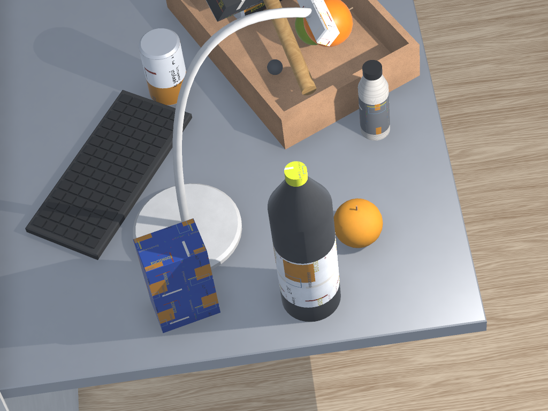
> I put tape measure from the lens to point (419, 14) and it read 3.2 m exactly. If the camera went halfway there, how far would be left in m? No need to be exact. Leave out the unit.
1.6
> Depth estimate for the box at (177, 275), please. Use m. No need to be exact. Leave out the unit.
2
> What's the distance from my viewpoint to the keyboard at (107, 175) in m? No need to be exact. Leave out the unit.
2.2
